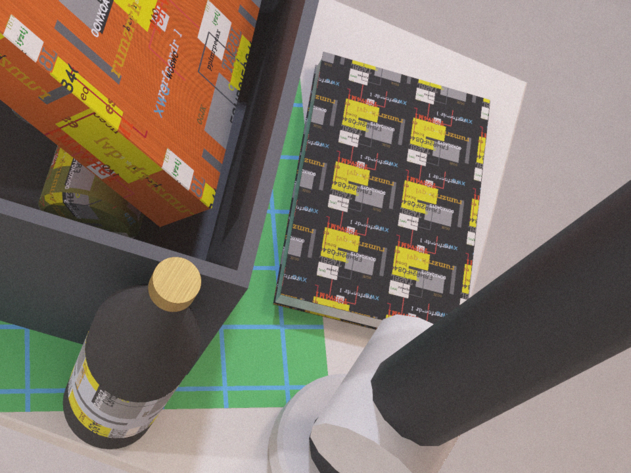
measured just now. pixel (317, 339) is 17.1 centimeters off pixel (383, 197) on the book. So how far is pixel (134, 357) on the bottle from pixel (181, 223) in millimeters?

341 millimeters.

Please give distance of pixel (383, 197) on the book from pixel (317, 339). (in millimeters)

171 millimeters.

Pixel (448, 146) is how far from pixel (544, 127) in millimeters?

1323 millimeters.

